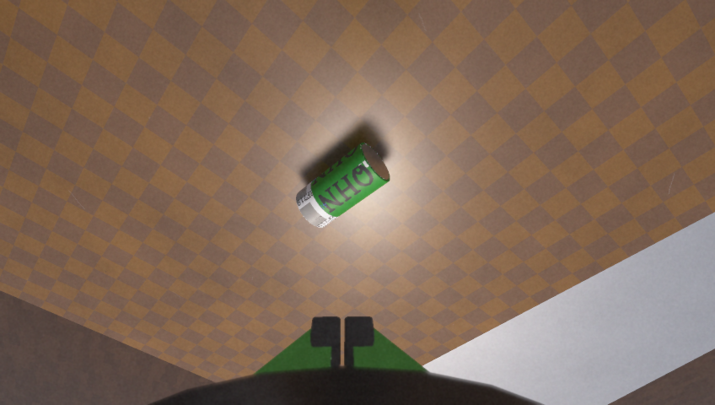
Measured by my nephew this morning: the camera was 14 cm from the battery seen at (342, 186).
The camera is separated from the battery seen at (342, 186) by 14 cm.
